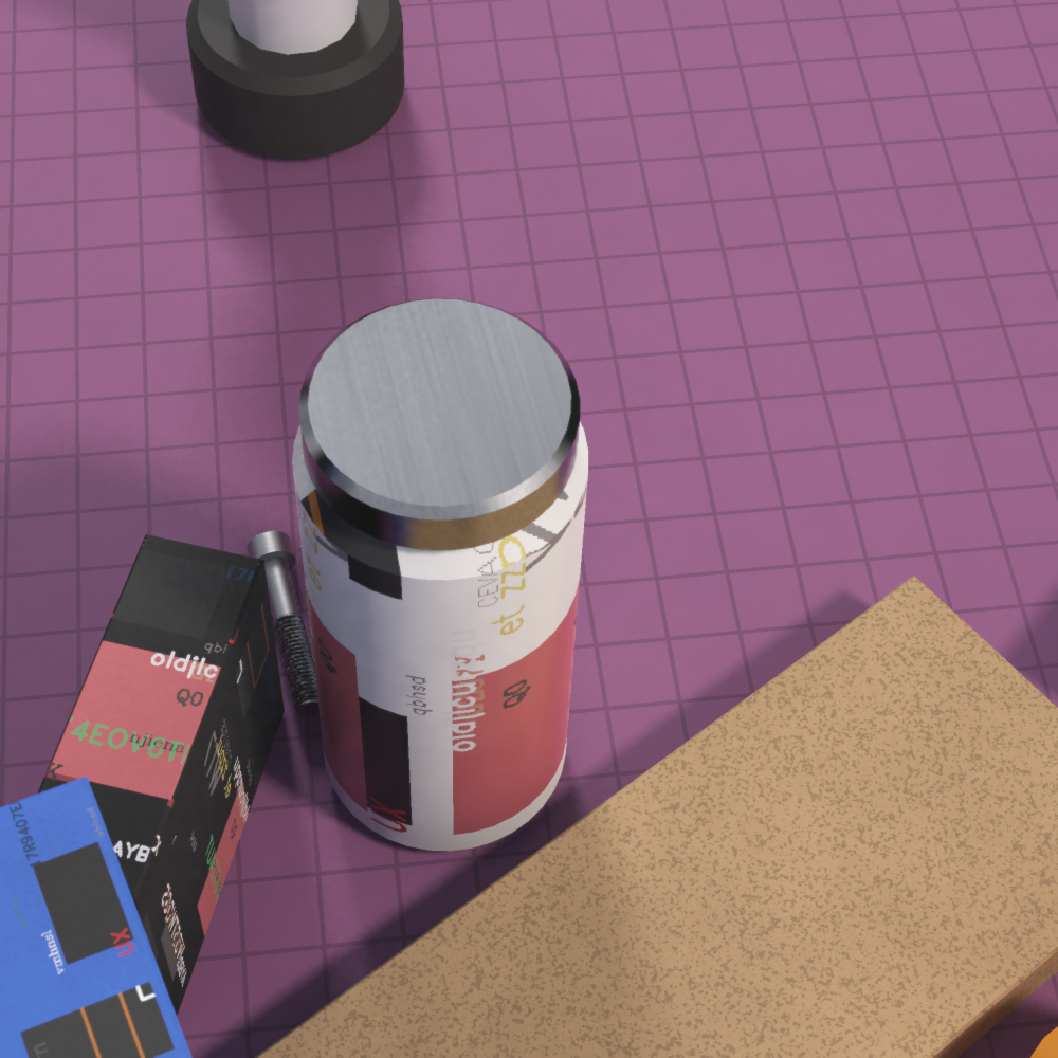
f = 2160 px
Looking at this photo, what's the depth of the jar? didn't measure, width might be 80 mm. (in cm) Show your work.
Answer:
Physical span ≈ 6.1 cm
Edge pixels: (305, 574), (579, 574)
Span in the image = 579 − 305 = 274 px
Depth = focal length × physical span ÷ span in the image = 2160 × 6.1 ÷ 274 = 48.1 cm
